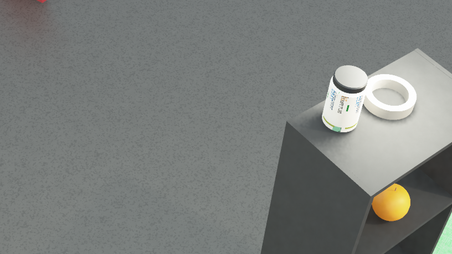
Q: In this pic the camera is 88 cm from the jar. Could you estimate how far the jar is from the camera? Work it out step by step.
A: Depth = 88.0 cm (as stated)
There's nothing to calculate: the depth is 88.0 cm.
